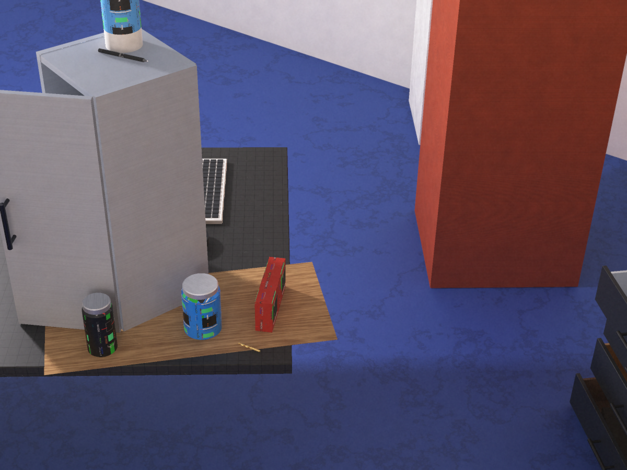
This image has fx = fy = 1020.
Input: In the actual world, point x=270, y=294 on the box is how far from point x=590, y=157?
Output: ~1.47 metres
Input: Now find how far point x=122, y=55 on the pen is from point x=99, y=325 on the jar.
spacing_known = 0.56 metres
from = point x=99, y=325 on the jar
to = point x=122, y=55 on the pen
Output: 0.56 metres
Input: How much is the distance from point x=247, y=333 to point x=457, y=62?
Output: ~1.24 metres
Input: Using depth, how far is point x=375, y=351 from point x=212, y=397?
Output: ~0.55 metres
